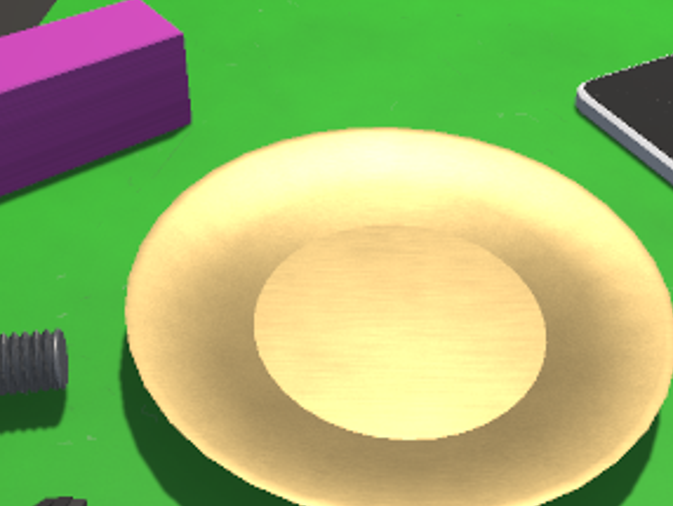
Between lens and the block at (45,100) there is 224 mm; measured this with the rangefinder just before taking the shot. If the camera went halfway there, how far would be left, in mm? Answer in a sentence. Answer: Going by the figure you gave, it's 112 mm.
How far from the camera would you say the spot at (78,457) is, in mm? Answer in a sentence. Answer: That's 176 mm.
